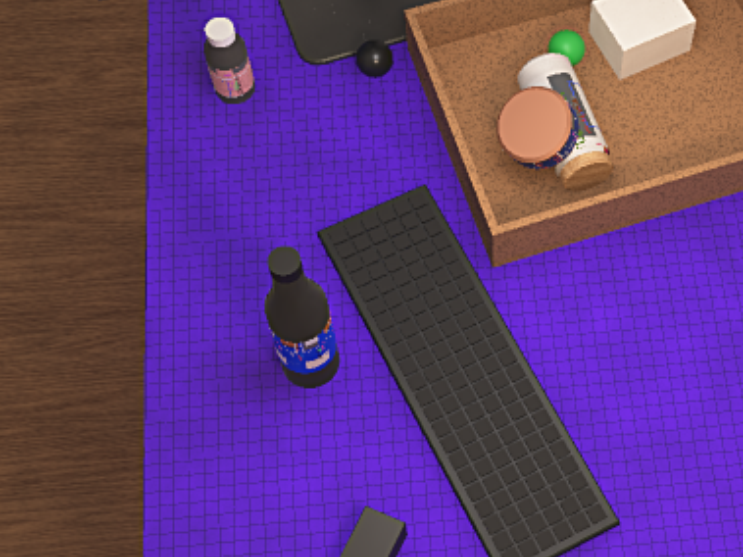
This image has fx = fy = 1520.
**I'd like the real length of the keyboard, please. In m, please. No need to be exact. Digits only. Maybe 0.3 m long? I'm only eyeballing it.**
0.4

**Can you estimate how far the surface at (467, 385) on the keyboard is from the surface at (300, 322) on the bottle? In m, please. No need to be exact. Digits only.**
0.2

